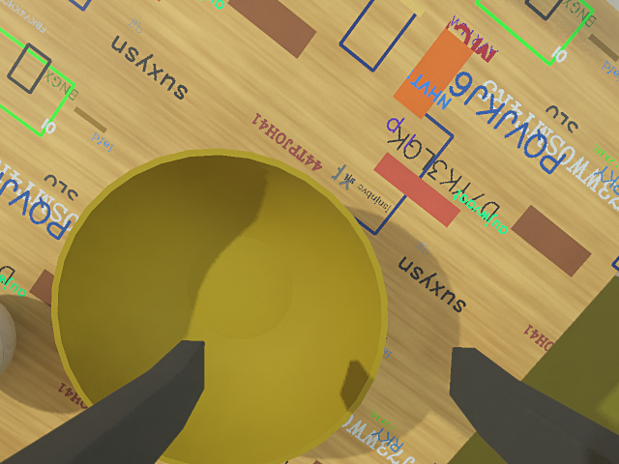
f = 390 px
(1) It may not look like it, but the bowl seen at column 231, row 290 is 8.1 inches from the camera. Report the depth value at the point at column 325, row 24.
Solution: The distance from the camera to the point at column 325, row 24 is 7.5 inches.
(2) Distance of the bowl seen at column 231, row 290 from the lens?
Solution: The range from the camera to the bowl seen at column 231, row 290 is 8.1 inches.
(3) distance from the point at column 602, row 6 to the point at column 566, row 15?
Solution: The straight-line distance between the point at column 602, row 6 and the point at column 566, row 15 is 0.7 inches.
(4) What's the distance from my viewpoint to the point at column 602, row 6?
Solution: Along the camera's viewing axis, the point at column 602, row 6 is 7.5 inches out.
